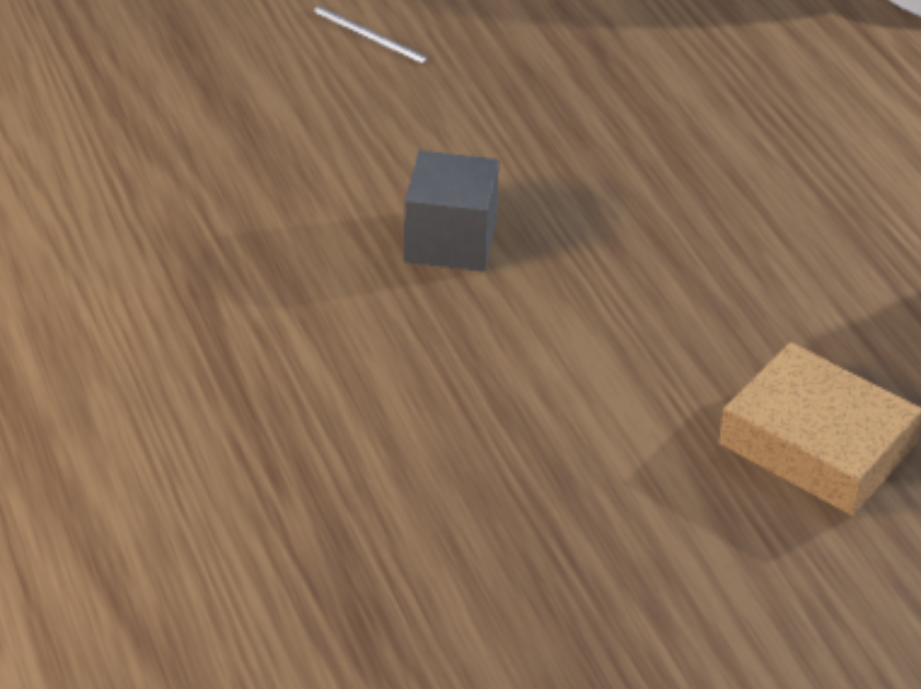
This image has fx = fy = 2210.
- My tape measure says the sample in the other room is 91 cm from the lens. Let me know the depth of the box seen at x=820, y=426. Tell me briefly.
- 101.1 cm.
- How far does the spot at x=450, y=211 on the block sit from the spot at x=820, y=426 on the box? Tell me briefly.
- It's about 21.6 cm.
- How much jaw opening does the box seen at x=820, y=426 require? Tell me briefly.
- It measures about 7.5 cm.
